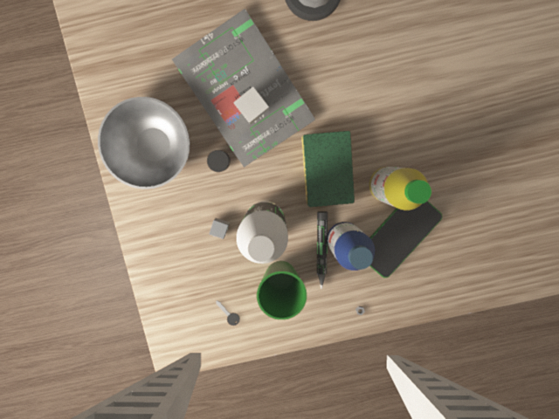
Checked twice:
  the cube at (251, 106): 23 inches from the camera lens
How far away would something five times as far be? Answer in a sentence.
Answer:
It works out to 115 inches.
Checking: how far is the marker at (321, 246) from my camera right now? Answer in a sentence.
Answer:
The marker at (321, 246) sits 25.4 inches from the camera.
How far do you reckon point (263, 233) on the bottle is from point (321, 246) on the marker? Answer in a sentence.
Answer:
From point (263, 233) on the bottle to point (321, 246) on the marker it is 7.5 inches.
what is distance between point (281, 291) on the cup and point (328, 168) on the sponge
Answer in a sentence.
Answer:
The direct distance between point (281, 291) on the cup and point (328, 168) on the sponge works out to 8.3 inches.
